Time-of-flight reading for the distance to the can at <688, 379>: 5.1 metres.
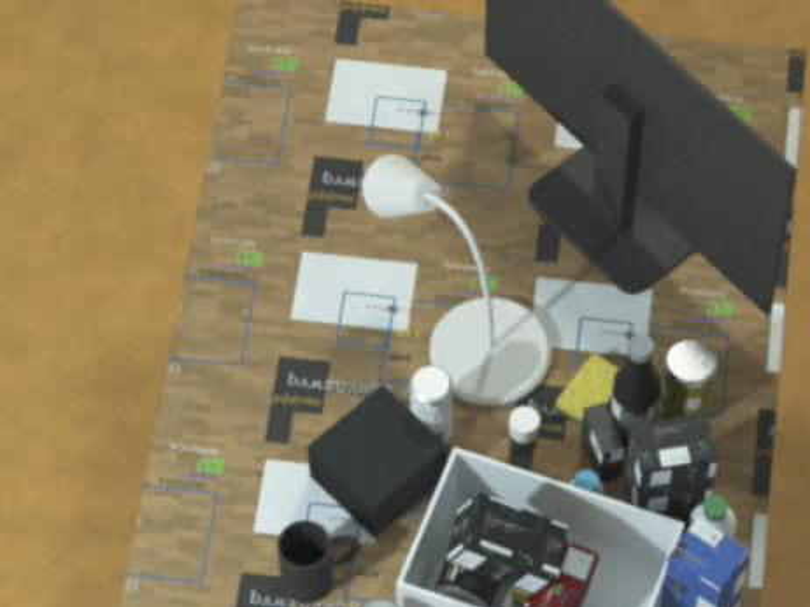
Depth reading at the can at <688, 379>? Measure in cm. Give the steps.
Depth = 510.0 cm (your figure)
Answer: 510.0 cm
